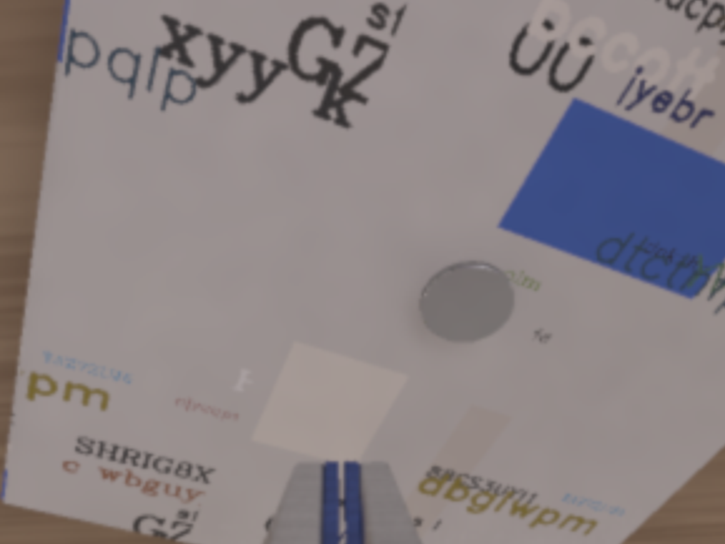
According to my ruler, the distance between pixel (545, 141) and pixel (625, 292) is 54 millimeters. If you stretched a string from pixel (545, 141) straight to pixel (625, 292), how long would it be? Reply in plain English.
The stated value is 54 millimeters.
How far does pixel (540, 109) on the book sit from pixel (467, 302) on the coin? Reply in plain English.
55 millimeters
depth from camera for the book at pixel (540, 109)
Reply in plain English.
It's 175 millimeters away.
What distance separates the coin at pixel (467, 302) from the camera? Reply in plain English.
Depth: 201 millimeters.
